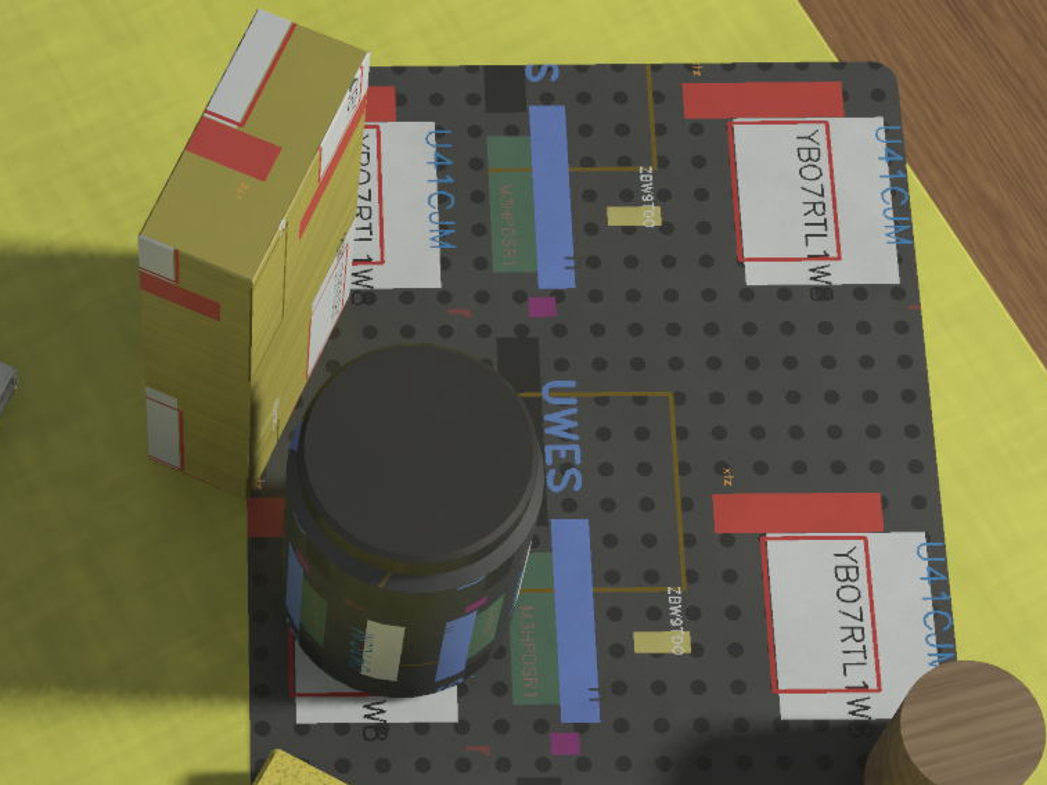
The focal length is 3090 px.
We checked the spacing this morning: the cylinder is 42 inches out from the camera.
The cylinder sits 42 inches from the camera.
